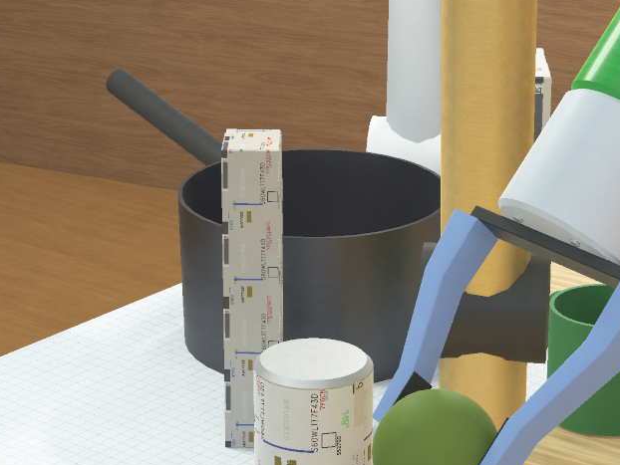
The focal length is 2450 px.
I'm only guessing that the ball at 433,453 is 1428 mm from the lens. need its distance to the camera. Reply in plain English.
Along the camera's viewing axis, the ball at 433,453 is 1043 mm out.
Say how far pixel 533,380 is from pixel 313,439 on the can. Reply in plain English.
The Euclidean distance from pixel 313,439 on the can to pixel 533,380 measures 308 mm.
